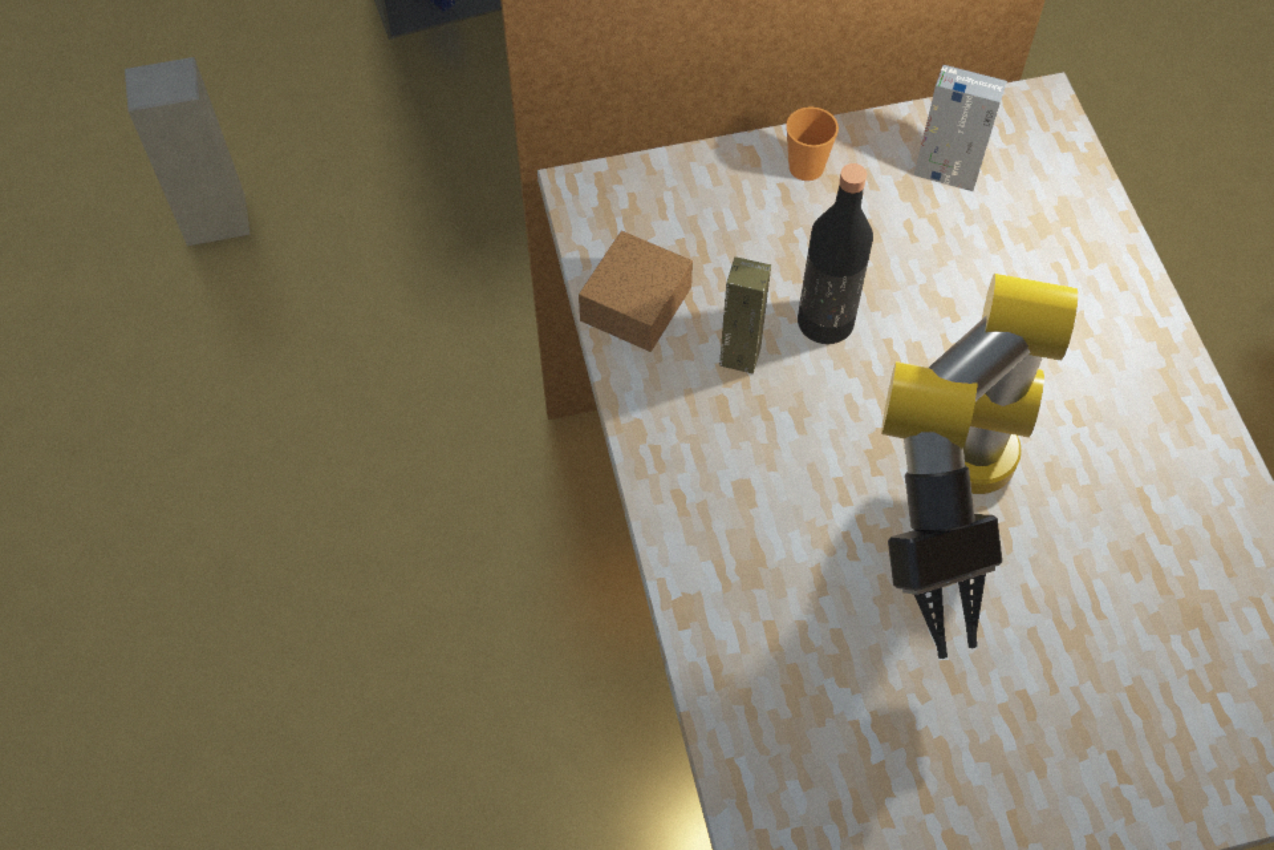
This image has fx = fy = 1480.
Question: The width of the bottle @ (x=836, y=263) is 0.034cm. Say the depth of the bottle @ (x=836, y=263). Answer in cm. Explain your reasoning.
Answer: 0.034cm can't be right, so I'll go by the picture.
Real size ≈ 7.4 cm
Opposite edges: (808, 248), (868, 258)
Apparent size = √((868 − 808)² + (258 − 248)²) = 61 px
Depth = focal length × real size / apparent size = 1480 × 7.4 / 61 = 179.5 cm
